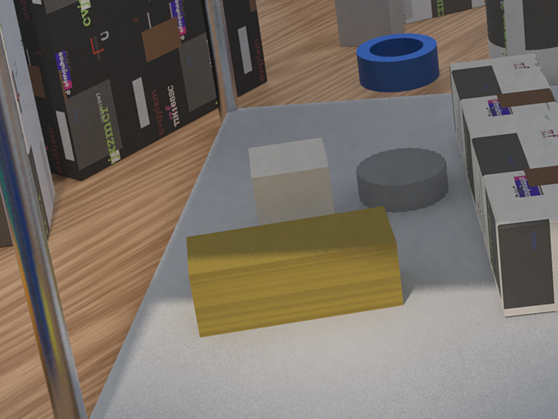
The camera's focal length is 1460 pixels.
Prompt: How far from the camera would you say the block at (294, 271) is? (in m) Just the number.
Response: 0.581

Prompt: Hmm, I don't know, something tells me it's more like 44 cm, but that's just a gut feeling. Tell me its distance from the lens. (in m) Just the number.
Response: 0.581

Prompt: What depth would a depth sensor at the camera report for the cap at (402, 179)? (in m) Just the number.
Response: 0.668

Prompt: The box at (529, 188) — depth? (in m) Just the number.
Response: 0.581

